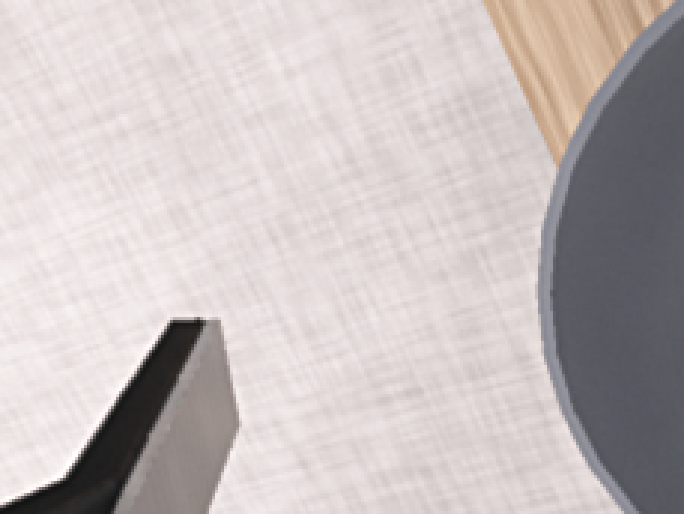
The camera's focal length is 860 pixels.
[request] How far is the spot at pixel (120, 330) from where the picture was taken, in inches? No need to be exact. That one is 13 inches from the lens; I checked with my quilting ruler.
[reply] 13 inches.
